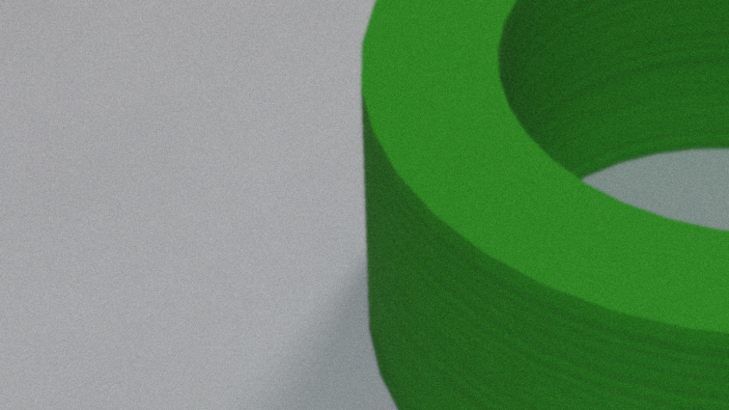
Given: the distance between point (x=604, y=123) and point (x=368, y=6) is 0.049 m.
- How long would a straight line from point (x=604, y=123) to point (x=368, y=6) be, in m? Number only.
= 0.049
